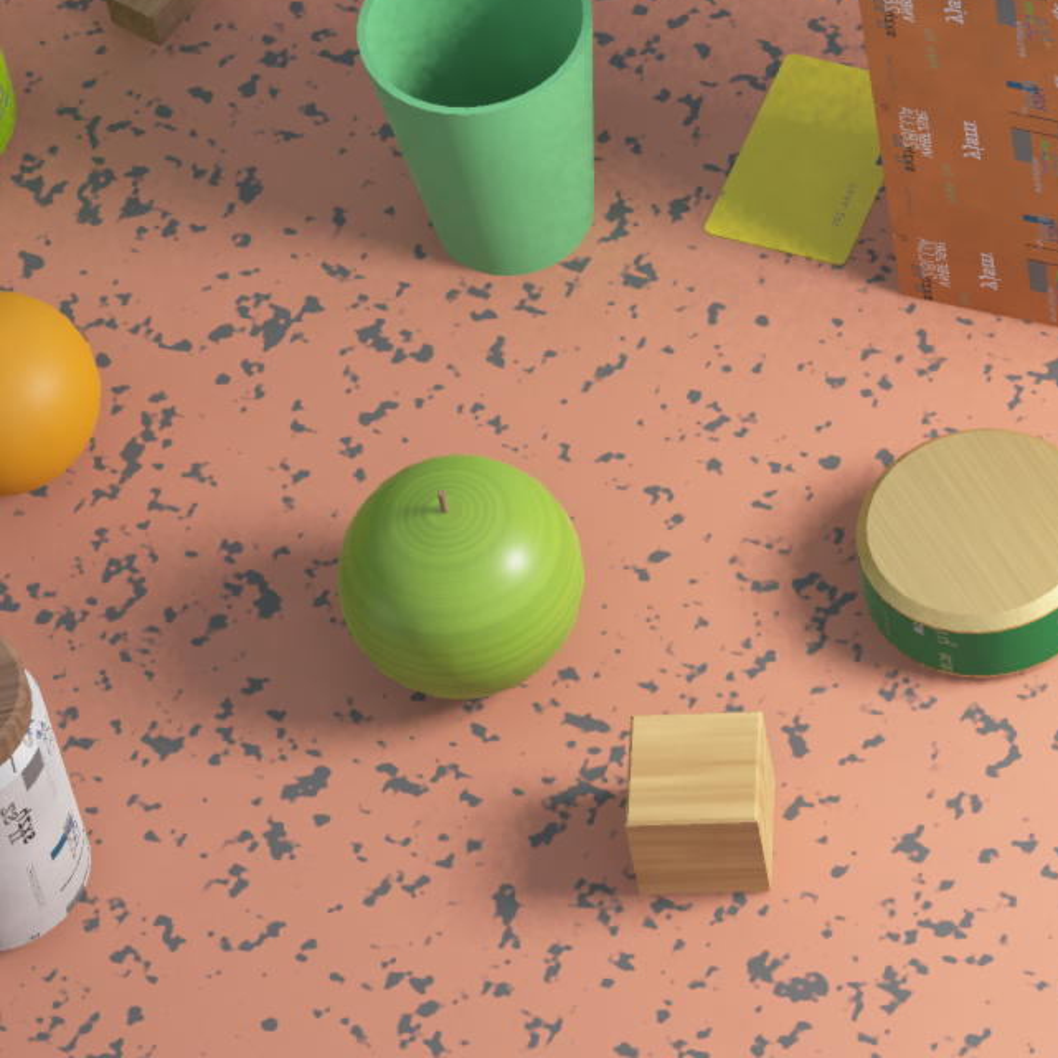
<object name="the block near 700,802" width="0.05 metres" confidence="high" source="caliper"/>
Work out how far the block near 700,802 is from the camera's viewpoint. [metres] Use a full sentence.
The camera is separated from the block near 700,802 by 2.51 metres.
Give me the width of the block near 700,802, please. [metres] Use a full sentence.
Edge to edge, the block near 700,802 spans 0.05 metres.
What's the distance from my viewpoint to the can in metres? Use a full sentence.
Seen from the camera, the can lies at a depth of 2.57 metres.
